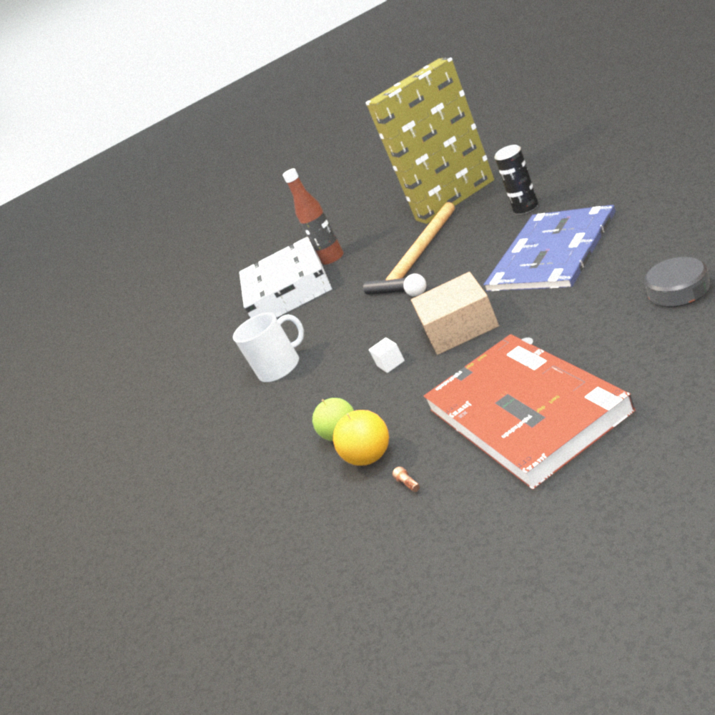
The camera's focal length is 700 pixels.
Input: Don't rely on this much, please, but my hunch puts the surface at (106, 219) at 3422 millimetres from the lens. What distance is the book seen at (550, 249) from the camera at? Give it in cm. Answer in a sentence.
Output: The distance between the lens and the book seen at (550, 249) is 126.3 centimeters.
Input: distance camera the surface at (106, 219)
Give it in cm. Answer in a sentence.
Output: The camera sees the surface at (106, 219) at a depth of 320.8 centimeters.
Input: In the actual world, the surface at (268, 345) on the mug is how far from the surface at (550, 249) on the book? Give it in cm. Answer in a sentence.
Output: As the crow flies, the surface at (268, 345) on the mug to the surface at (550, 249) on the book is 54.3 centimeters.
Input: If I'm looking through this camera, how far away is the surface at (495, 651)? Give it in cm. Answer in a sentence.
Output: The camera is separated from the surface at (495, 651) by 70.7 centimeters.
